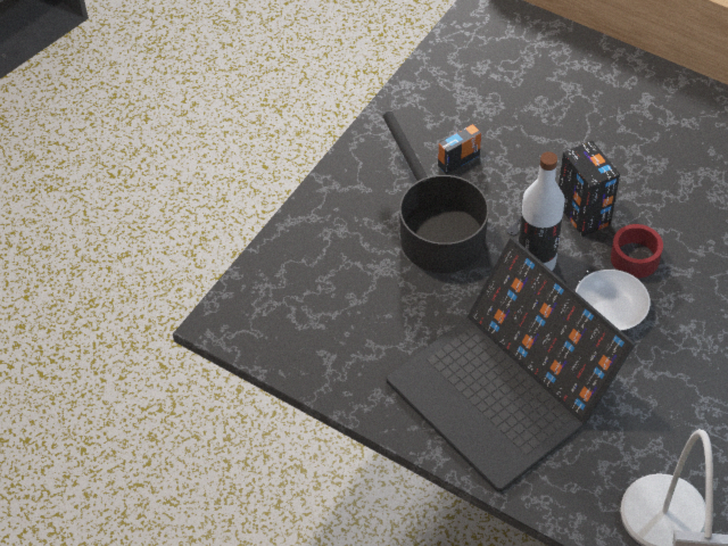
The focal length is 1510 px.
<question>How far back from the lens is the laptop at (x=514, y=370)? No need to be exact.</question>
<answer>2.8 m</answer>
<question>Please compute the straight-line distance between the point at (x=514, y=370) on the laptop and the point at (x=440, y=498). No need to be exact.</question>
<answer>1 m</answer>
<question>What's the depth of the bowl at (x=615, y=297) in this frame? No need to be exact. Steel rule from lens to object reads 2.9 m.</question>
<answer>2.9 m</answer>
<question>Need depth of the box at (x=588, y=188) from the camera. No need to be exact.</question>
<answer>2.9 m</answer>
